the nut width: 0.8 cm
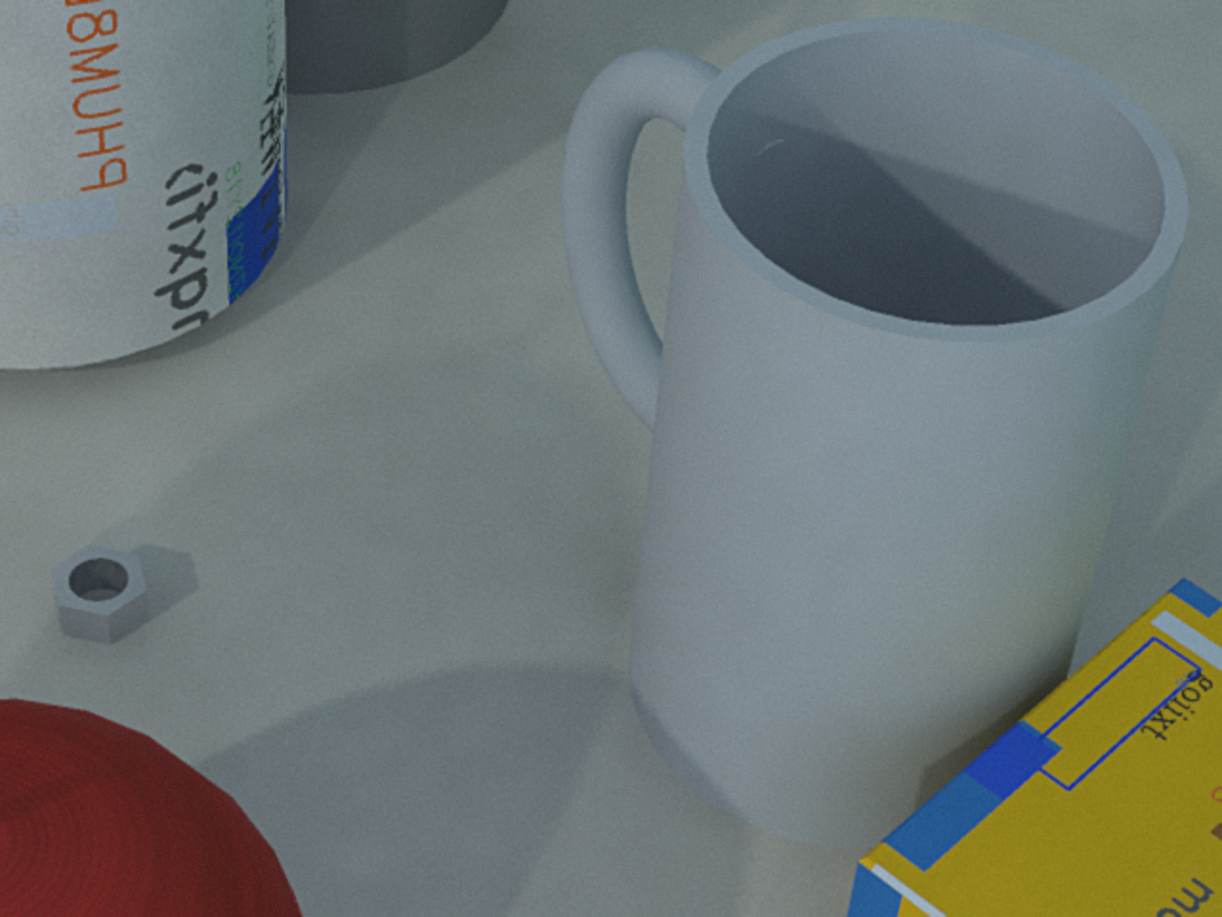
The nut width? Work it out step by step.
Physical span = 0.8 cm, as given
Answer: 0.8 cm
